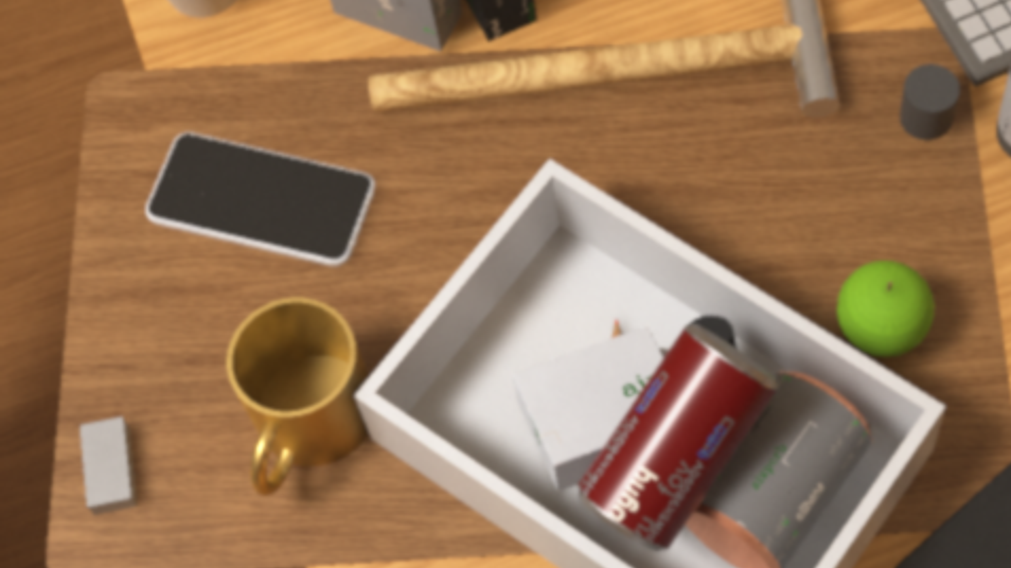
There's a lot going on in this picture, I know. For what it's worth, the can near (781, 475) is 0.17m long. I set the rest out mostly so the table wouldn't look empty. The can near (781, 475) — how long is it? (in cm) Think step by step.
Physical size ≈ 17.0 cm (your figure)
Answer: 17.0 cm
